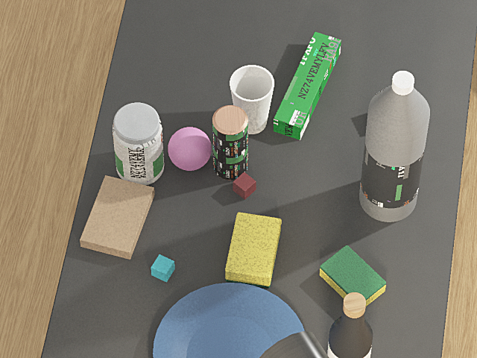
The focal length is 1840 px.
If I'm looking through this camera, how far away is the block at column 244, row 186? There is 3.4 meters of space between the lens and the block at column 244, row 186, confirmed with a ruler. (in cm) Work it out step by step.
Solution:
Depth = 340.0 cm (given)
There's nothing to calculate: the depth is 340.0 cm.
